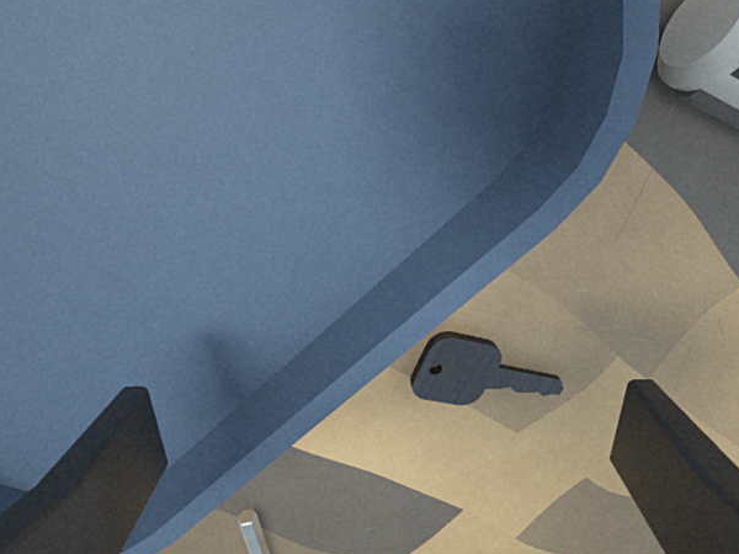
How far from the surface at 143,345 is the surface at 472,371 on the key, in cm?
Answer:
9.2 cm
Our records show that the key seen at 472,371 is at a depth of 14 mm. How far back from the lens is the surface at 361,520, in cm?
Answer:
17.6 cm
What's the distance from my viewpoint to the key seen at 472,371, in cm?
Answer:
I think there's been a mix-up: it looks like 14.3 cm, not 14 mm.
